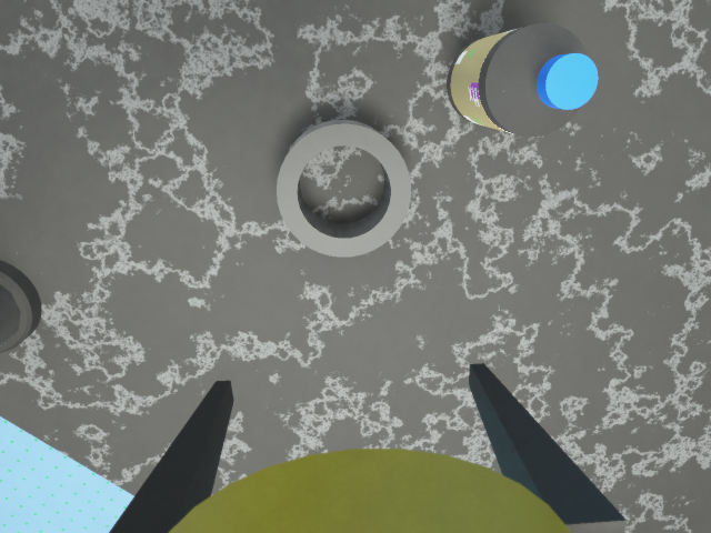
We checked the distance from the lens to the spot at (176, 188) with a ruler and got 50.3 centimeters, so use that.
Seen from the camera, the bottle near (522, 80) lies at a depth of 34.6 centimeters.
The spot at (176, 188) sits 50.3 centimeters from the camera.
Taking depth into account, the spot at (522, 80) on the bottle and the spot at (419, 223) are 20.7 centimeters apart.
